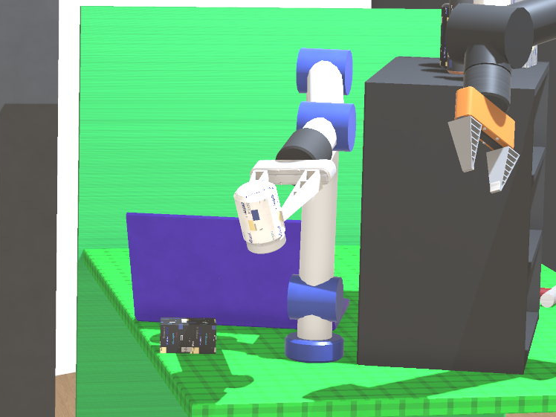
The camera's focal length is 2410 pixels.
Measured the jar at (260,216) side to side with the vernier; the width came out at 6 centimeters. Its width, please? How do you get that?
Physical size ≈ 6.0 cm (given)
Answer: 6.0 cm
